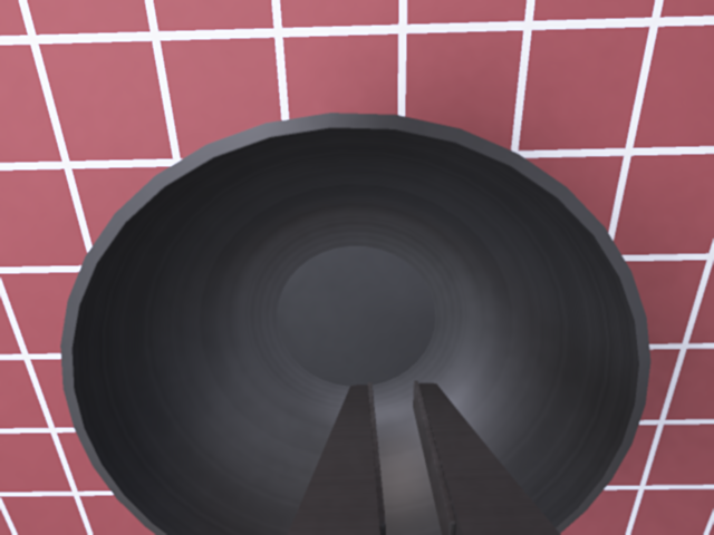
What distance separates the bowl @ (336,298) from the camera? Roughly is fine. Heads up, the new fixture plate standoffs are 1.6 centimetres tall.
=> 17 centimetres.
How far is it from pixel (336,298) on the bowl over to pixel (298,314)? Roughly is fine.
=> 2 centimetres.
